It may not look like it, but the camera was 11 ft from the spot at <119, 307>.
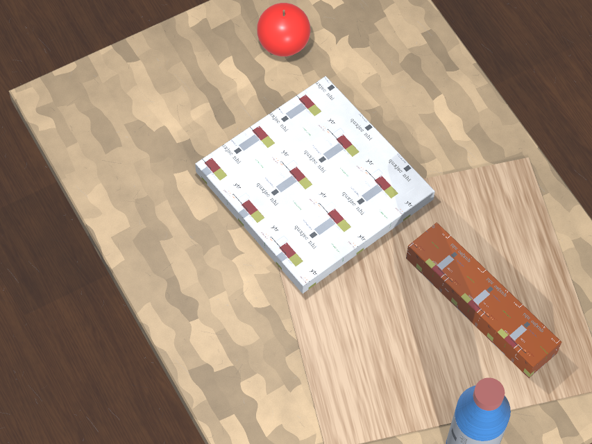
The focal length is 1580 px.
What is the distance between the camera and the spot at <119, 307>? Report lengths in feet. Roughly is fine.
The camera is 11 ft from the spot at <119, 307>.

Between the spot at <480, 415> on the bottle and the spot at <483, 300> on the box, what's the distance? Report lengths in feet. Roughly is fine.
It comes to 1 ft.

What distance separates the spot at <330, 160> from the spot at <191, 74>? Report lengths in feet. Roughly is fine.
I get 1 ft.

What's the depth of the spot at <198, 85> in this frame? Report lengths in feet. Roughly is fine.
The camera is 8 ft from the spot at <198, 85>.

